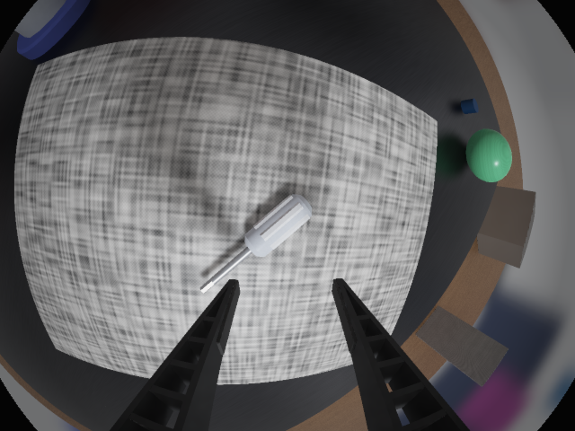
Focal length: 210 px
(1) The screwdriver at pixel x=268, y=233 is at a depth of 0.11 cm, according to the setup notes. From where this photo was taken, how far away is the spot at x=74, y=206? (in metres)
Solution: That's 0.085m.
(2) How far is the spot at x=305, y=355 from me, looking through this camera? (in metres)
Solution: 0.162m or so.
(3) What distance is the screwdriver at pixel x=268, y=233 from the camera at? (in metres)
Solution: Roughly 0.11m. The 0.11 cm figure must have the wrong number or unit.
